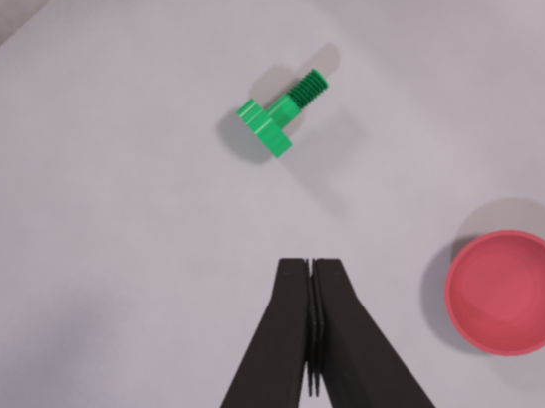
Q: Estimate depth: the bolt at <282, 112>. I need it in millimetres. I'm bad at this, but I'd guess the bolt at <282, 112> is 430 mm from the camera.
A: 301 mm
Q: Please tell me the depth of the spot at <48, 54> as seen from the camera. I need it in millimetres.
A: 334 mm
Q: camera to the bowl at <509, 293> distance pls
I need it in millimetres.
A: 321 mm
